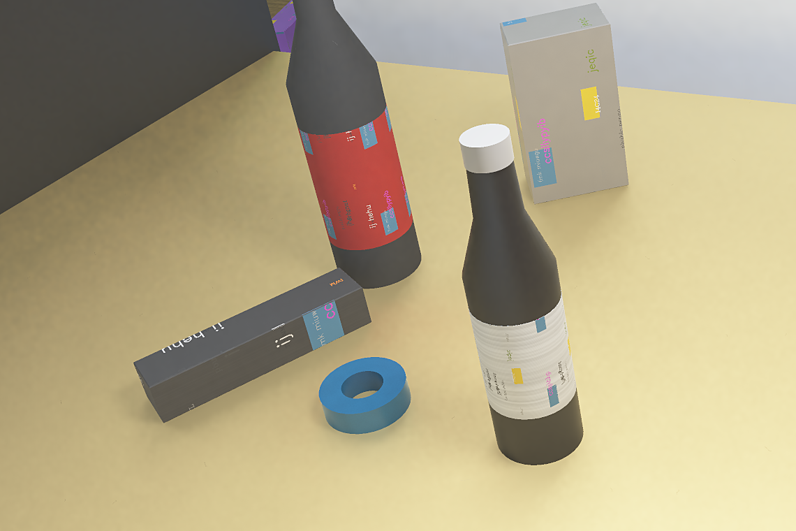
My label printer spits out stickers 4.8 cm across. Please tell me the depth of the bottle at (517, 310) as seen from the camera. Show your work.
Physical size: about 5.8 cm
Edges: (467, 302), (560, 286)
Size in the image = sqrt((560 - 467)^2 + (302 - 286)^2) = 94 px
Focal length: about 1120 px
Distance from the camera = focal length * physical size / size in the image = 1120 * 5.8 / 94 = 69.1 cm
